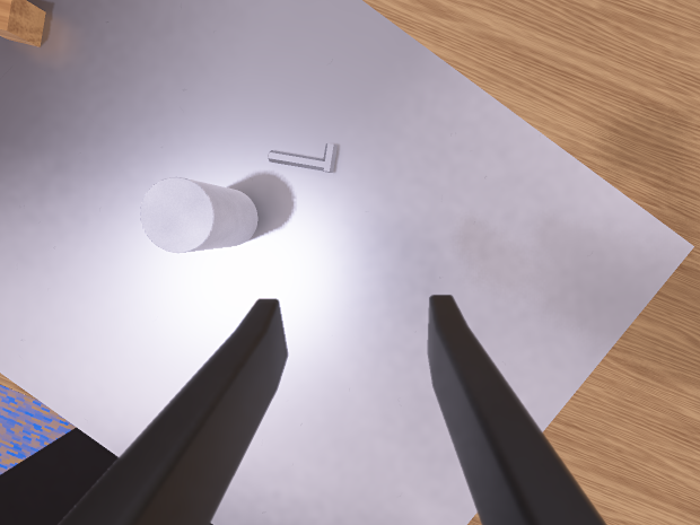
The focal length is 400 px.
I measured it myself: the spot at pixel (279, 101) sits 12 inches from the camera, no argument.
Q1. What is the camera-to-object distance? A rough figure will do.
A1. The camera sees the spot at pixel (279, 101) at a depth of 12 inches.

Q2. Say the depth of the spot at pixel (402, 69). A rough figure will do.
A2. The spot at pixel (402, 69) sits 11 inches from the camera.

